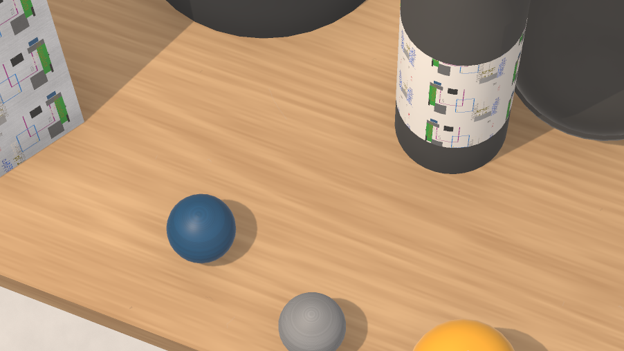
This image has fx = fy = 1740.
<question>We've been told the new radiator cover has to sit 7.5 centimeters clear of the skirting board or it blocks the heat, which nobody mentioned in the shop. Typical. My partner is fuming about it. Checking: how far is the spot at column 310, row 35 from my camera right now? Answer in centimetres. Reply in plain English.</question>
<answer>Roughly 121.2 cm.</answer>
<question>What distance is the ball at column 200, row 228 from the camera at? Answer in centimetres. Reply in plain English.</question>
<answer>Around 110.4 cm.</answer>
